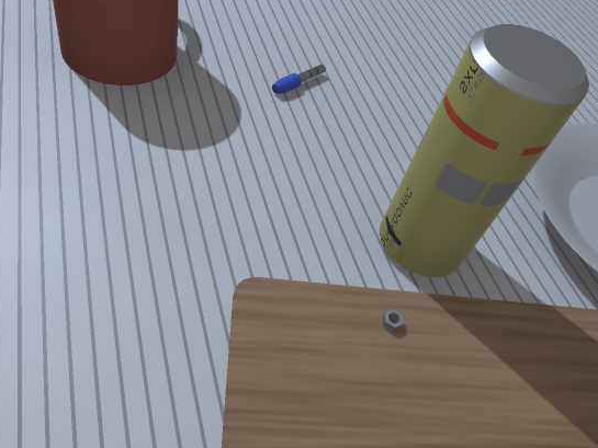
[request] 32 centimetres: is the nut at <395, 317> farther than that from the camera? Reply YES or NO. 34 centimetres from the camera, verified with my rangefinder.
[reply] YES
